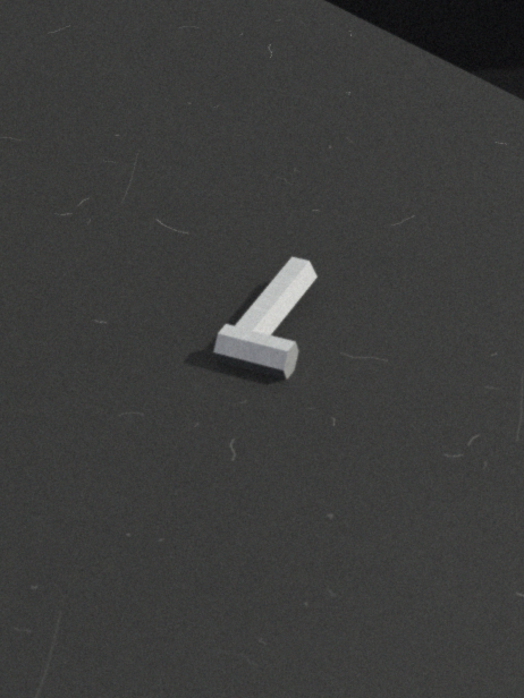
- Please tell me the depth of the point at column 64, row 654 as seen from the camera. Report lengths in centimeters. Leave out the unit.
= 48.6
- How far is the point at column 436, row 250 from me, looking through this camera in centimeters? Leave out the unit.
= 60
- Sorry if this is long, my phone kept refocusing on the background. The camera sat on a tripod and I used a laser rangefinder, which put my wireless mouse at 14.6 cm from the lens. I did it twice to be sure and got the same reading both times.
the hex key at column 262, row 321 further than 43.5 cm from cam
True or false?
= true
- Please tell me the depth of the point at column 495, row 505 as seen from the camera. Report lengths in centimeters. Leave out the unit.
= 52.5
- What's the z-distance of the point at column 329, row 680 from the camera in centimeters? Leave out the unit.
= 48.2
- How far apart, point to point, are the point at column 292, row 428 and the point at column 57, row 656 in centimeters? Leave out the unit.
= 8
